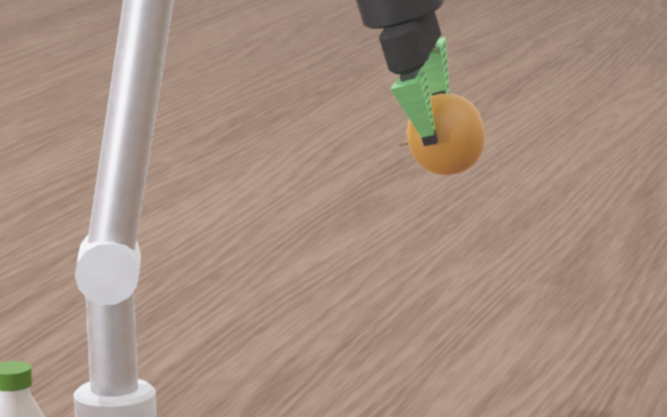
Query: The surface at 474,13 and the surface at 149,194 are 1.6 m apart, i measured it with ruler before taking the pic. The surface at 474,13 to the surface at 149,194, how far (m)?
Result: 1.6 m
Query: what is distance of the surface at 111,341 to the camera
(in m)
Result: 1.9 m
